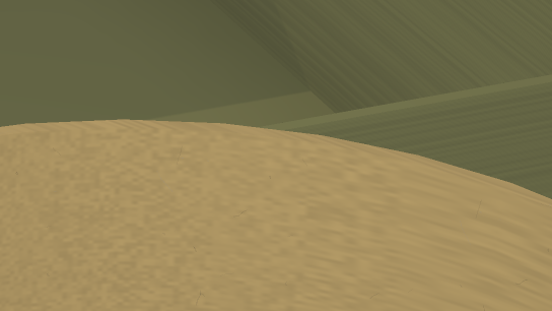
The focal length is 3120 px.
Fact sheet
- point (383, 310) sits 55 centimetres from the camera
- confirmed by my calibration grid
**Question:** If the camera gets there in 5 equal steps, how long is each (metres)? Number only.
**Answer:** 0.11

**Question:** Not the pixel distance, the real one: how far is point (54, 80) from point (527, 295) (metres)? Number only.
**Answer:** 0.283

